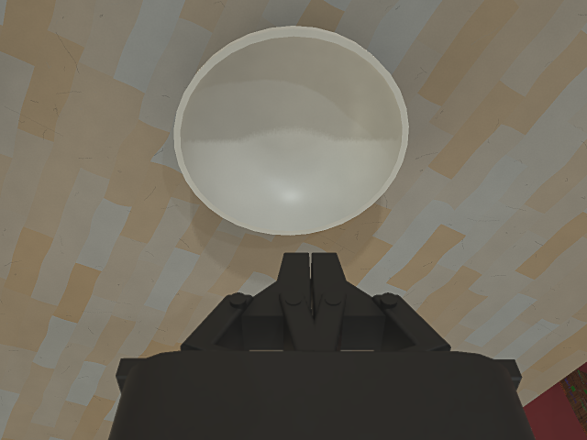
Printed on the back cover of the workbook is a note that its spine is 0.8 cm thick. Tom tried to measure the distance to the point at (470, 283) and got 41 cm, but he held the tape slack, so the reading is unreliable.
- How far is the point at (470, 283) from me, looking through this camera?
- Measured from the camera, the point at (470, 283) is 37 cm away.
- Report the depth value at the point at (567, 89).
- The point at (567, 89) has a depth from the camera of 28.3 cm.
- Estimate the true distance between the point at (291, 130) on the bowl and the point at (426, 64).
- Taking depth into account, the point at (291, 130) on the bowl and the point at (426, 64) are 7.5 cm apart.
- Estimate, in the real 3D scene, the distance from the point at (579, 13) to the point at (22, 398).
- A string stretched from the point at (579, 13) to the point at (22, 398) would measure 45.8 cm.
